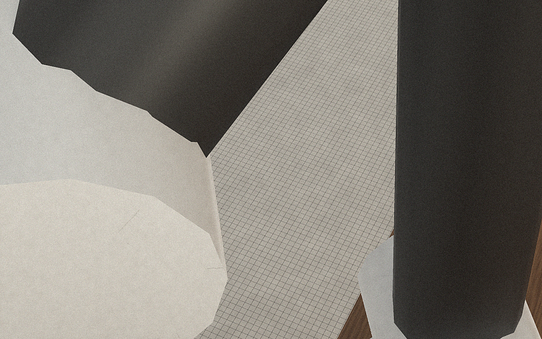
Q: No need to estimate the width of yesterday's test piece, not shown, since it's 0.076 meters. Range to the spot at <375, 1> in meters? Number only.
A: 2.038
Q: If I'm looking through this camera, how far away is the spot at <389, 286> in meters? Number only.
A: 0.562
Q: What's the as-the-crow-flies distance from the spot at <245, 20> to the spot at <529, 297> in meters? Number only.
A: 0.536
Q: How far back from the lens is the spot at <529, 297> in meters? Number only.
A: 0.729
